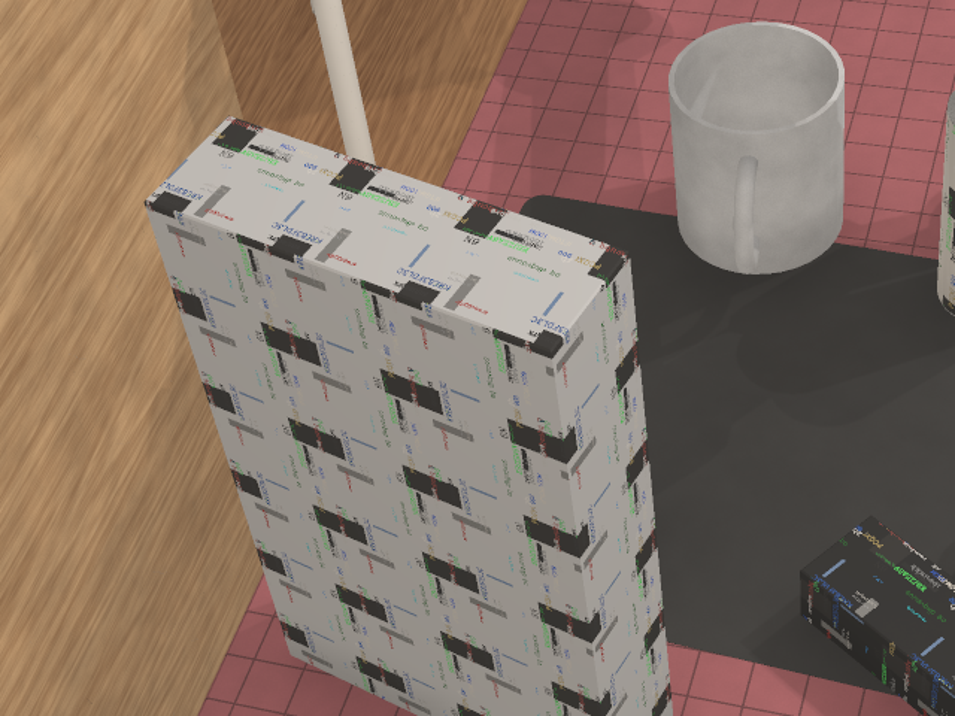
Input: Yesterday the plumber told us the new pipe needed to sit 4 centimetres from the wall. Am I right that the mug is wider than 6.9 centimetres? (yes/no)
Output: Yes
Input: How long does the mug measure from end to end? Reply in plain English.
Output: The true length of the mug, not its pixel size, is 13.5 centimetres.
